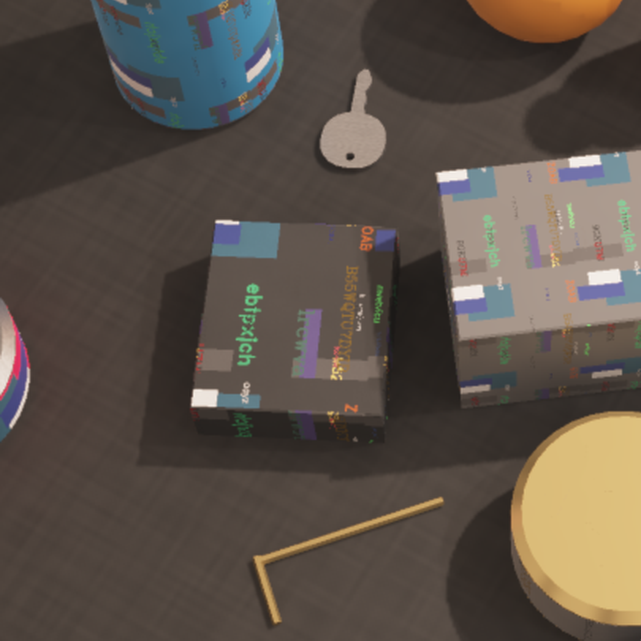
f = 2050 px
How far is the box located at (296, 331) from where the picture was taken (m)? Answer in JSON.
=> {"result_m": 0.804}
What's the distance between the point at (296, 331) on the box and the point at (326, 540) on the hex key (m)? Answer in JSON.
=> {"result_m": 0.082}
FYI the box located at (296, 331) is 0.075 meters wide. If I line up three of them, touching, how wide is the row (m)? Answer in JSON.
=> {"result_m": 0.225}
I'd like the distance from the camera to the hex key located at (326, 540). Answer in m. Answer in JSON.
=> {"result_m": 0.785}
